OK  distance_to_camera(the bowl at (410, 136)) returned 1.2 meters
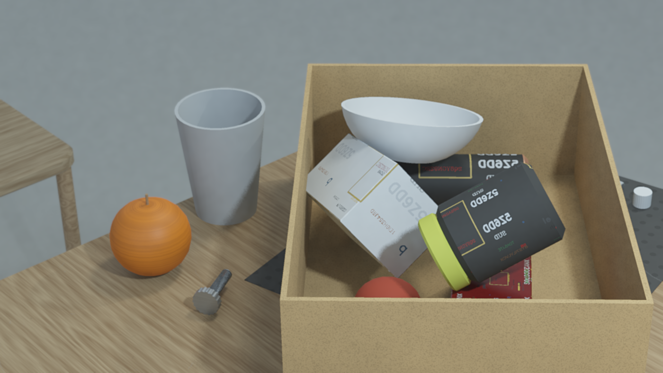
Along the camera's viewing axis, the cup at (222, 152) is 1.265 meters out.
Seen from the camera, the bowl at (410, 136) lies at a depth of 1.2 meters.
